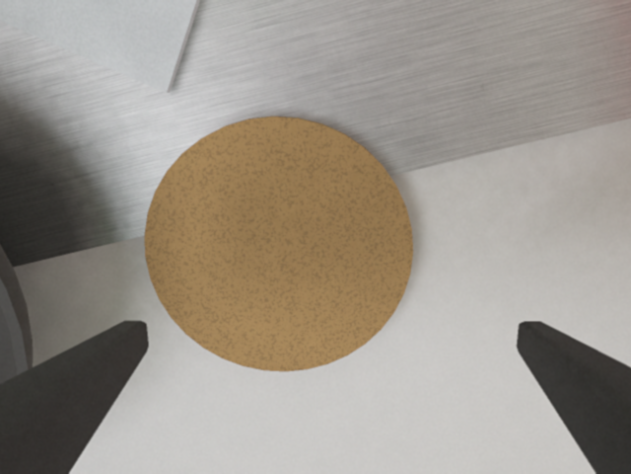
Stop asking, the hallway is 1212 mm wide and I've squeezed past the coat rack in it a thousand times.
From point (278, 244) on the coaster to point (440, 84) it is 71 mm.
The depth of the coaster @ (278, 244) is 165 mm.
